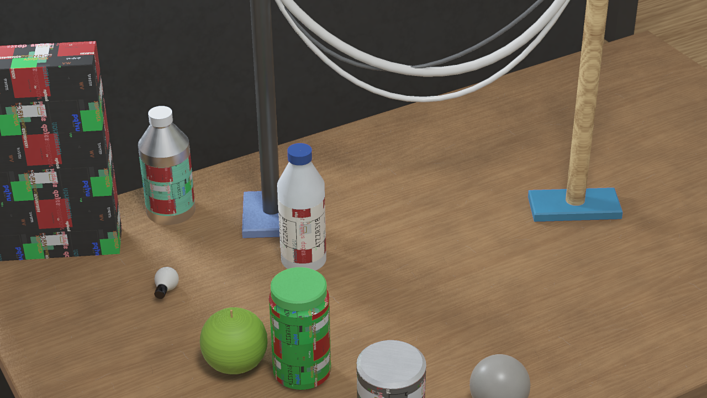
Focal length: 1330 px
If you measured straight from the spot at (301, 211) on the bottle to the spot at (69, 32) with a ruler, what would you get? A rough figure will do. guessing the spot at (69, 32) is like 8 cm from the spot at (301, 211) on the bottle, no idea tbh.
47 cm

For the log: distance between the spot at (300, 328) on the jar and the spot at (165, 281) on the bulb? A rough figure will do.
26 cm

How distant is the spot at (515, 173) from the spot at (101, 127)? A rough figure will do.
60 cm

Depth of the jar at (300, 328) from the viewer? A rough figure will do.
147 cm

